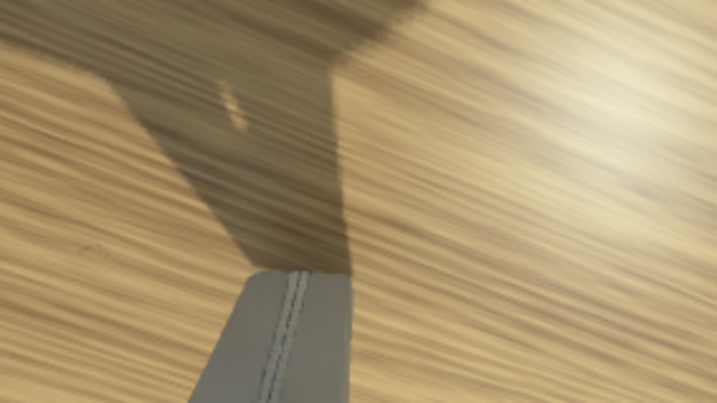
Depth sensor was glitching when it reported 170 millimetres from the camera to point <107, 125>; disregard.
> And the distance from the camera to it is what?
Approximately 130 millimetres
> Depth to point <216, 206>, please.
Approximately 137 millimetres
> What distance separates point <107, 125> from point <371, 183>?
Approximately 39 millimetres
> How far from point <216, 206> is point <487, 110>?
Approximately 48 millimetres
